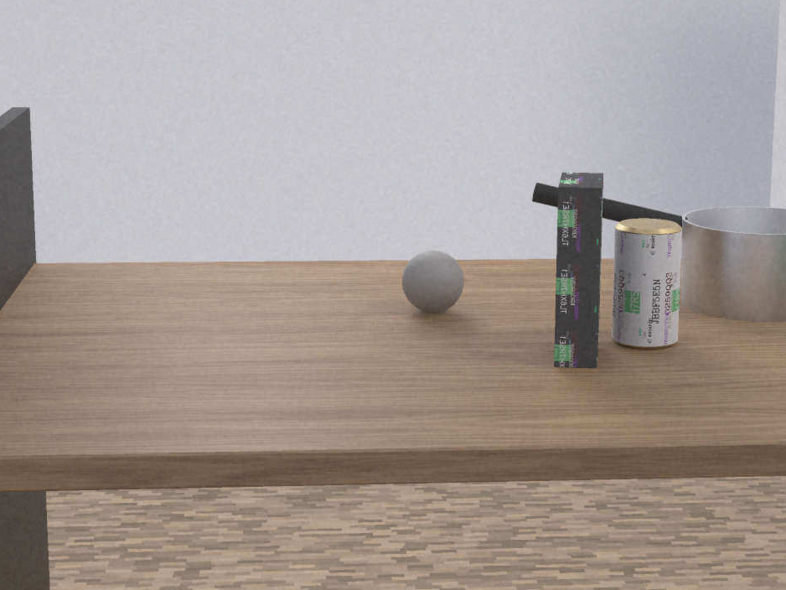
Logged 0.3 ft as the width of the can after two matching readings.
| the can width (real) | 0.3 ft. |
